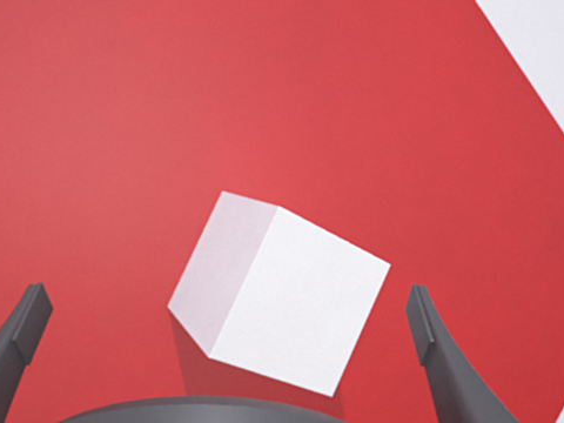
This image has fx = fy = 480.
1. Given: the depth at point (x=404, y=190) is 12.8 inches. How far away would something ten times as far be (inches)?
128
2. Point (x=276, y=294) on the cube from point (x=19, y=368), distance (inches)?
4
